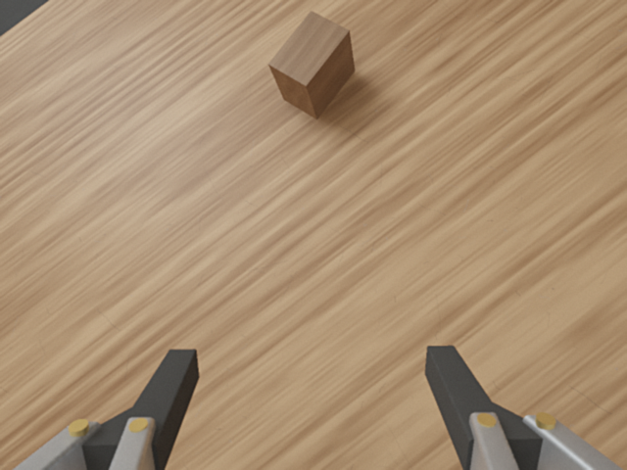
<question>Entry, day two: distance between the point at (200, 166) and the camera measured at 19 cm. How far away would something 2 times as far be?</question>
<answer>38 cm</answer>
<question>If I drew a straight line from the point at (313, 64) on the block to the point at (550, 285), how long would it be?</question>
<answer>~11.6 cm</answer>
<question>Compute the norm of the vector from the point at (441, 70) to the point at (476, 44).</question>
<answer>~1.8 cm</answer>
